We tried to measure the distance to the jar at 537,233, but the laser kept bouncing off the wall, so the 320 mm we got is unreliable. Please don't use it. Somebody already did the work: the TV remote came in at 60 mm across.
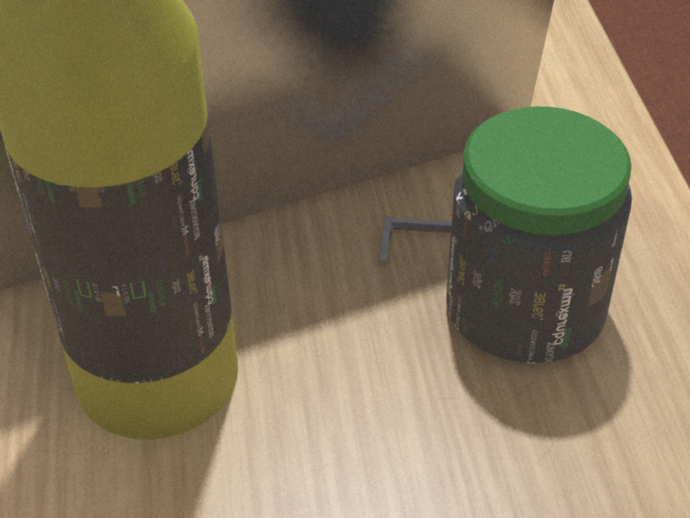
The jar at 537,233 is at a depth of 482 mm.
